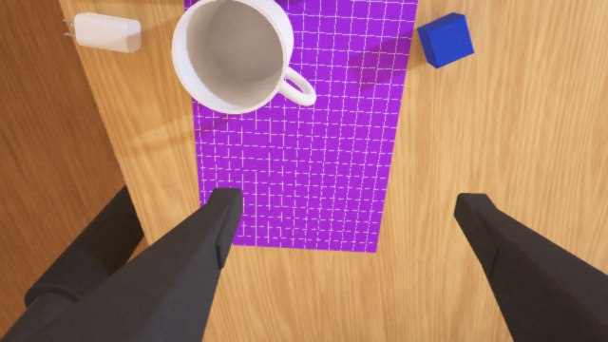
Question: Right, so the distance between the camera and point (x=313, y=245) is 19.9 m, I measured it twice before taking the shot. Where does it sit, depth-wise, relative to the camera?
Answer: That 19.9 m doesn't fit this picture. I'd estimate 19.9 inches.

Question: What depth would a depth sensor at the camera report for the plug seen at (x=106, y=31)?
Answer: approx. 14.2 inches

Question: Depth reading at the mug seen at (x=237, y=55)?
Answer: approx. 15.6 inches

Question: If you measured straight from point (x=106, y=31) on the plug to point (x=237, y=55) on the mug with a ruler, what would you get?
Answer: approx. 4.8 inches

